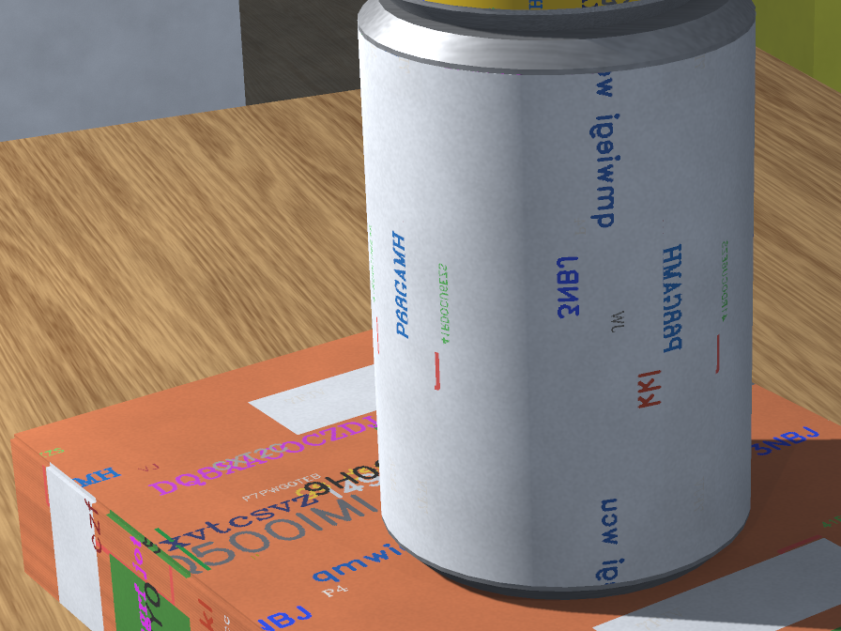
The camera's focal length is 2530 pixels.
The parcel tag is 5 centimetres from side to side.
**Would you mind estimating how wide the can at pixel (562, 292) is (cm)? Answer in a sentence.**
I'd estimate 7 centimetres.

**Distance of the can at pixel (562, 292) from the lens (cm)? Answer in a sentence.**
The depth is 45 centimetres.

